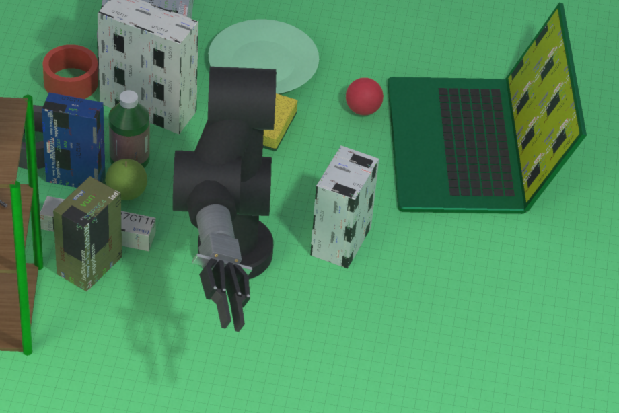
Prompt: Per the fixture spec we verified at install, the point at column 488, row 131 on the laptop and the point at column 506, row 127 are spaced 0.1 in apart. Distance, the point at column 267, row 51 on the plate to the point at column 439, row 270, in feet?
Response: 1.9 feet

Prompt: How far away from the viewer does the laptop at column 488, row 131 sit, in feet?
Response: 11.4 feet

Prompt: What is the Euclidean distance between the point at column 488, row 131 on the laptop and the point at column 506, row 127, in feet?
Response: That 0.1 in doesn't fit this picture. I'd estimate 0.1 feet.

